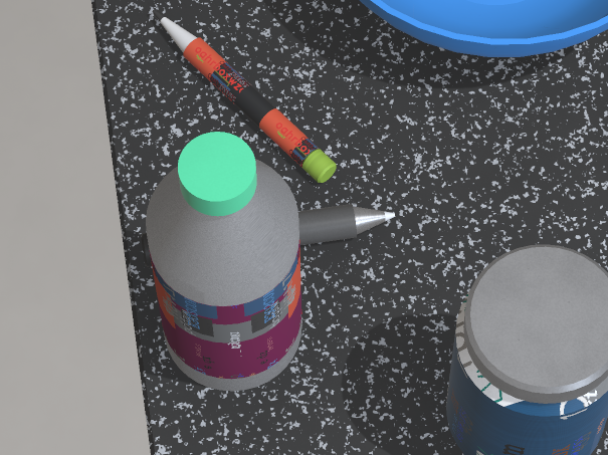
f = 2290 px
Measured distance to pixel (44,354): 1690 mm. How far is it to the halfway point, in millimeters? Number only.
845
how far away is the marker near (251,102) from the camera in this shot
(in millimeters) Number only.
1059
